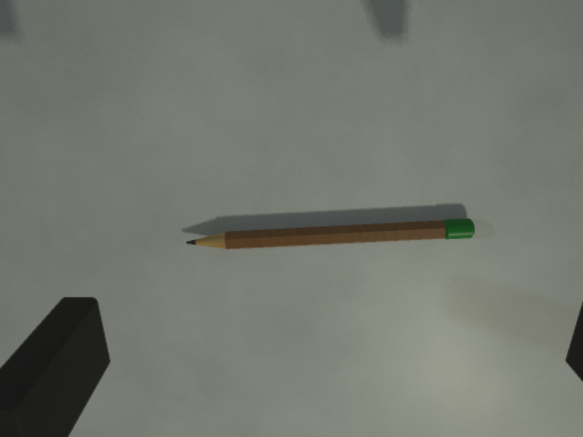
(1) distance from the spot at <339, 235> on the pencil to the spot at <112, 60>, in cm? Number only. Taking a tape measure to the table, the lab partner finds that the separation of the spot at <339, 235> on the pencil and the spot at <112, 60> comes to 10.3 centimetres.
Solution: 10.3
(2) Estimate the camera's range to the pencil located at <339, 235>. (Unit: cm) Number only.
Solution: 16.7
